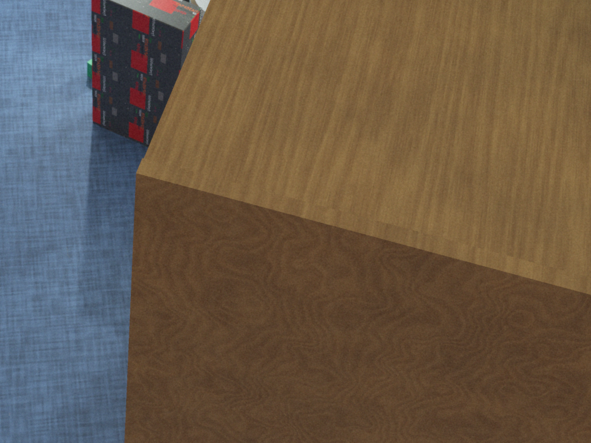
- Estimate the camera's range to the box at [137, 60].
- ~977 millimetres
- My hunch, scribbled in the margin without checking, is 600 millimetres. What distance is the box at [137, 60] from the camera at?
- ~977 millimetres
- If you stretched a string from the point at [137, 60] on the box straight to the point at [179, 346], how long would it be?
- ~524 millimetres
